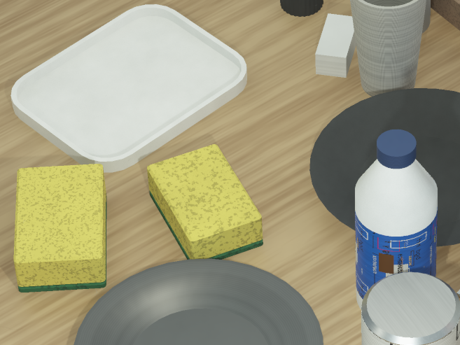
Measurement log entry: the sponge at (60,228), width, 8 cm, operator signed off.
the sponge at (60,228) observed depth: 204 cm.
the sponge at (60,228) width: 8 cm.
